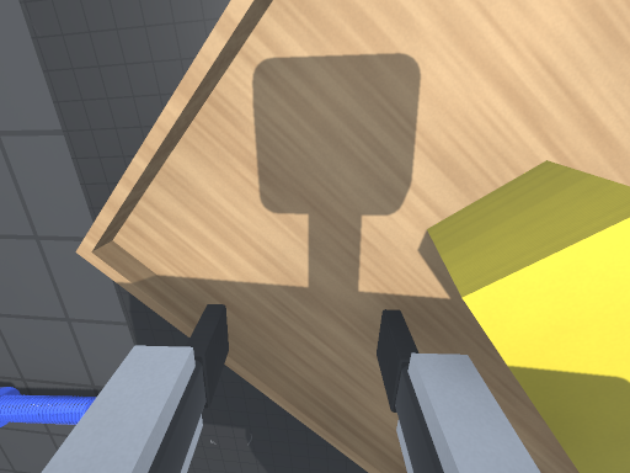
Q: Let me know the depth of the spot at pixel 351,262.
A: 10.8 centimetres
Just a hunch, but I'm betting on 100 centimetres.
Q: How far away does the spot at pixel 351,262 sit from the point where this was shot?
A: 10.8 centimetres
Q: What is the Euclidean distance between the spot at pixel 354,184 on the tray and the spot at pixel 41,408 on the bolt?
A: 17.6 centimetres
